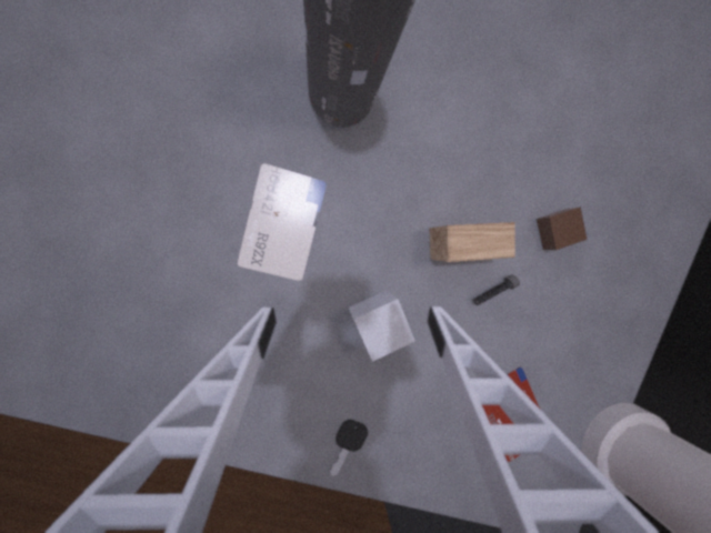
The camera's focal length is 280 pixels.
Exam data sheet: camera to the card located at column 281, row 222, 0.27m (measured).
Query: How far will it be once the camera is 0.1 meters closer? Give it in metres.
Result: 0.17
